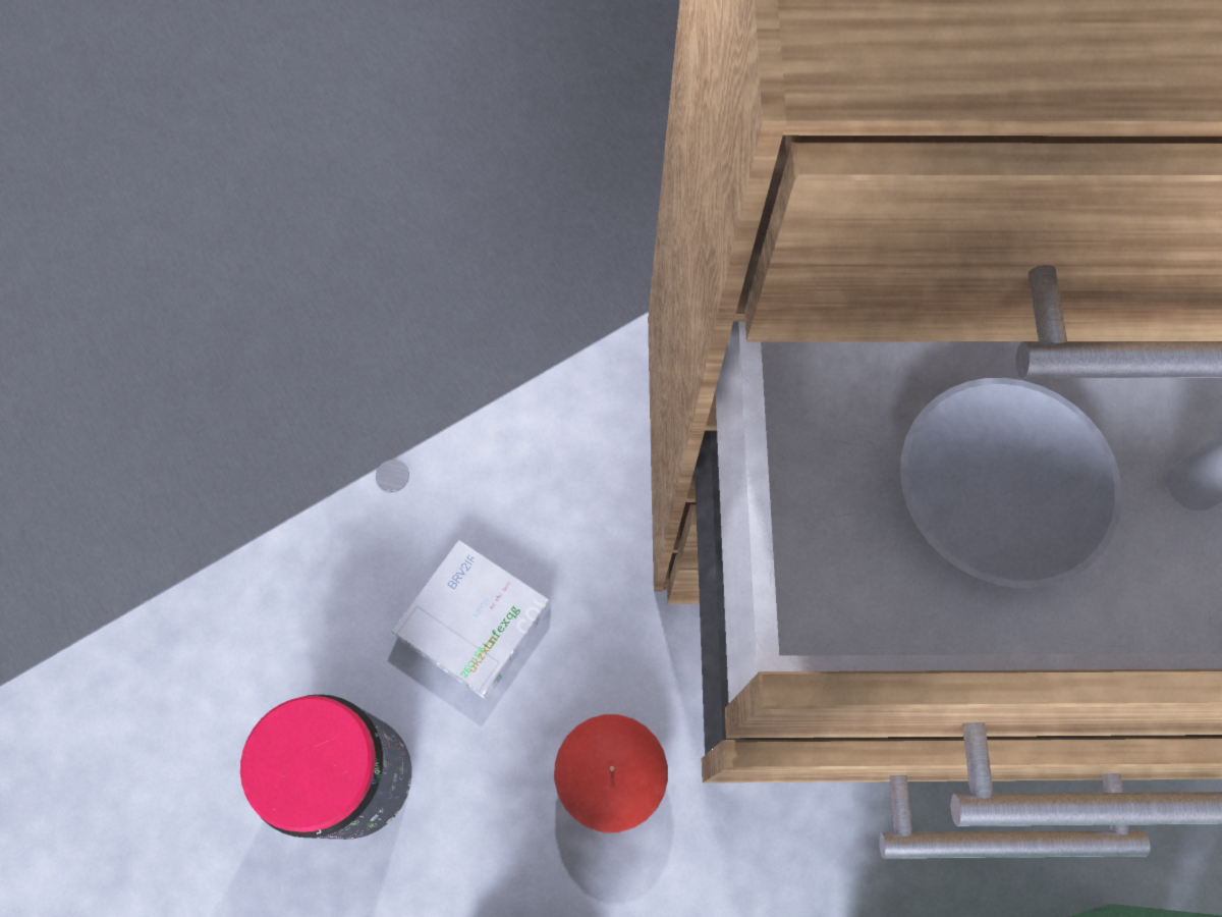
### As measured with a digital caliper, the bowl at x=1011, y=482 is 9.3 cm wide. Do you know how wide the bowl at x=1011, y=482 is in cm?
9.3 cm

